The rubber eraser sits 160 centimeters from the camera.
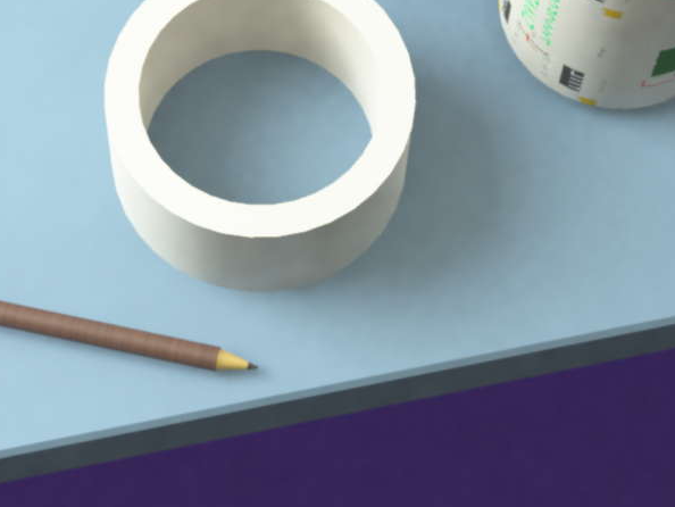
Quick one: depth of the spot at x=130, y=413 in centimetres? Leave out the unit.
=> 82
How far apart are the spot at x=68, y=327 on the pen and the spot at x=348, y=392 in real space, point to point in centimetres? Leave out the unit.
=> 9.1
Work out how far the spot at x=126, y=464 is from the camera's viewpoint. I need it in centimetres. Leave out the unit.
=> 152.8
